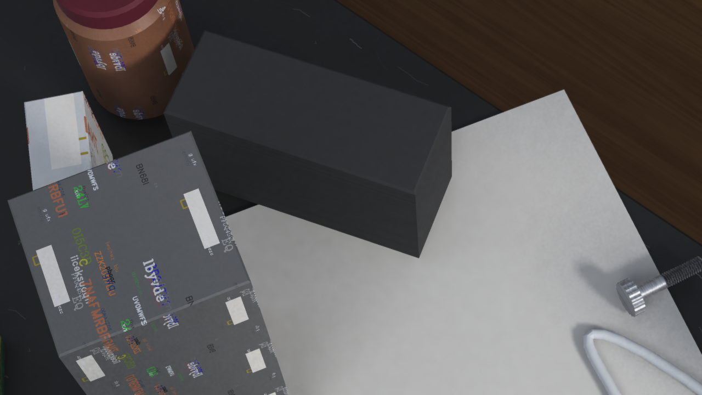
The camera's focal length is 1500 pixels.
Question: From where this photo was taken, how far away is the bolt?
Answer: 76.3 cm

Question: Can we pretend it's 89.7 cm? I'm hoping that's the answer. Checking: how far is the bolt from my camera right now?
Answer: 76.3 cm

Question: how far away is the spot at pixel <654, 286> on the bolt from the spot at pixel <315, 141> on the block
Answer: 18.8 cm

